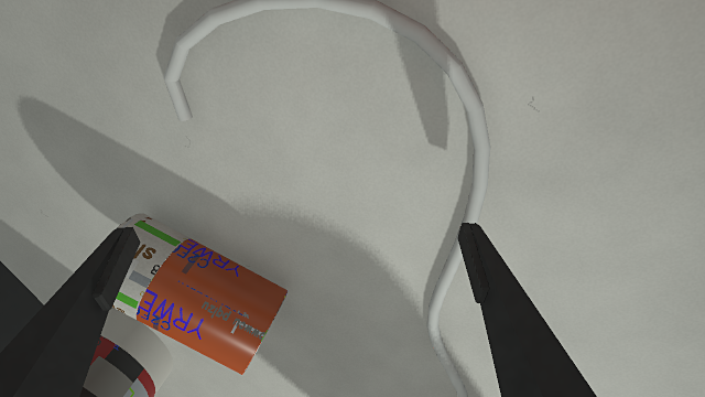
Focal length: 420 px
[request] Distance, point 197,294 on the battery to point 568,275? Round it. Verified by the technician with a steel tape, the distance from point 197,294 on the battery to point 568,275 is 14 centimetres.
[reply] 14 centimetres
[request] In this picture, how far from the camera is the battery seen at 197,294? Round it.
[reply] About 17 centimetres
